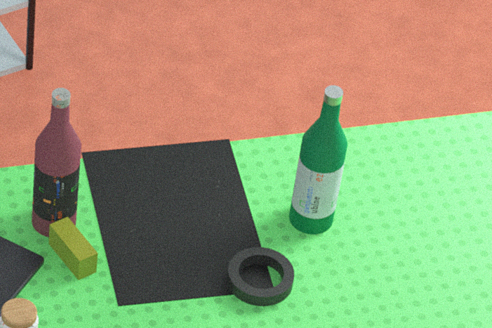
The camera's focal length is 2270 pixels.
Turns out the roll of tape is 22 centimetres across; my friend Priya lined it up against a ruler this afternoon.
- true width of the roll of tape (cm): 22
